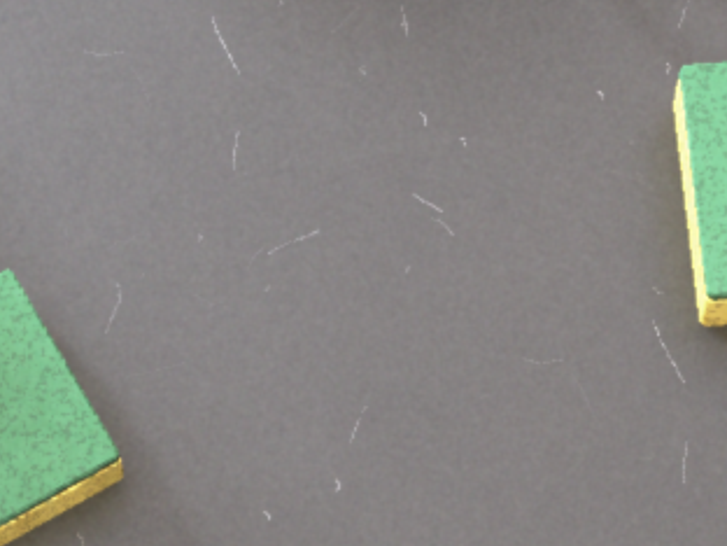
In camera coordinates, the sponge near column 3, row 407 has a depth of 134cm.
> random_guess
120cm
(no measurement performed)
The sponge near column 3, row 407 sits 134cm from the camera.
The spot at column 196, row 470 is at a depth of 136cm.
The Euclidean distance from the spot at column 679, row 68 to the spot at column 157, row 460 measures 26cm.
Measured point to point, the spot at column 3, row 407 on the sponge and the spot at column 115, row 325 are 6cm apart.
